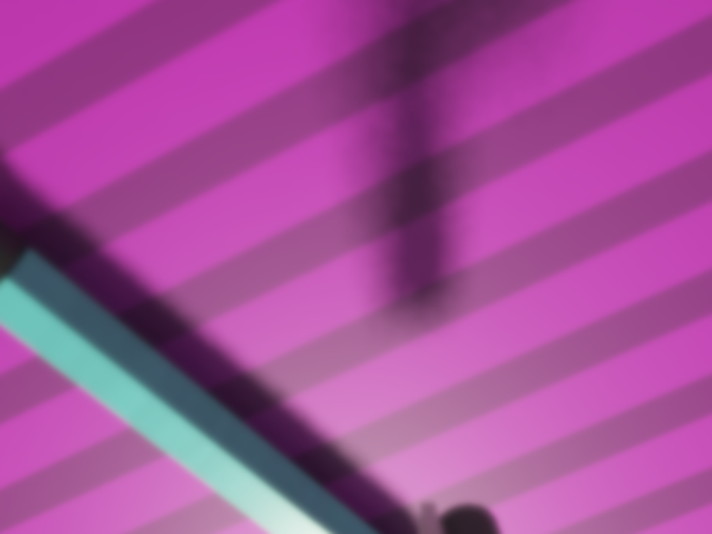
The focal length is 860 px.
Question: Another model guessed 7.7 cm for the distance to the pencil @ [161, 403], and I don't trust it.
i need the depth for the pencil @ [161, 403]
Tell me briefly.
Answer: Close to 9.4 cm.

